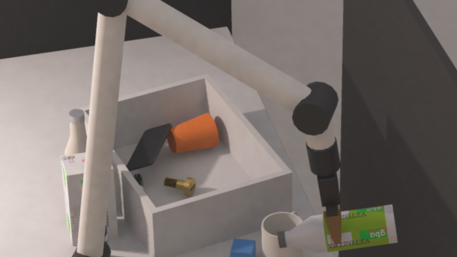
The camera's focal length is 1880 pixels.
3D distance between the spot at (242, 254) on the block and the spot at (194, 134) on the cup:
0.39 meters
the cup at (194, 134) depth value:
3.92 meters
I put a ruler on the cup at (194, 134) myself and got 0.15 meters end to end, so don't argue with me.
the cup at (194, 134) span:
0.15 meters
